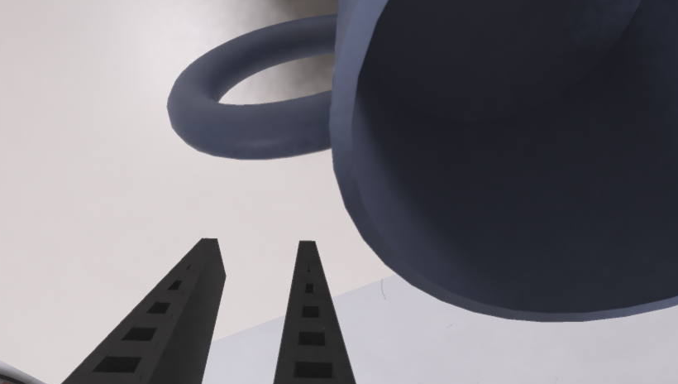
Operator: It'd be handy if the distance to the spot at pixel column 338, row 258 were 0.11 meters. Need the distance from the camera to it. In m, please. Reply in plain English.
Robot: Somewhere near 0.193m.
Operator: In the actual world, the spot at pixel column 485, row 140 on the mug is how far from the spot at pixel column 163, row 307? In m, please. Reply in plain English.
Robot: Close to 0.102m.
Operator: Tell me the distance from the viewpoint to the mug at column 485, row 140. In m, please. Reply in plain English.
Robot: Around 0.134m.
